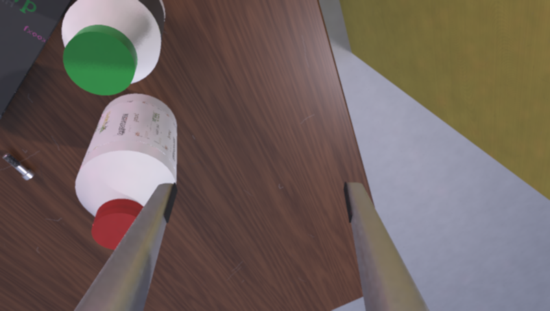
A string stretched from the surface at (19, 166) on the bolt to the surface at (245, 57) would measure 217 mm.
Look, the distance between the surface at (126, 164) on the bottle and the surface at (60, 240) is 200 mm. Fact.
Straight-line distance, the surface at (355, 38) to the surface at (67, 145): 969 mm.
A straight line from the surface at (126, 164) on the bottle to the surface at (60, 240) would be 200 mm long.
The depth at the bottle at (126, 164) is 209 mm.
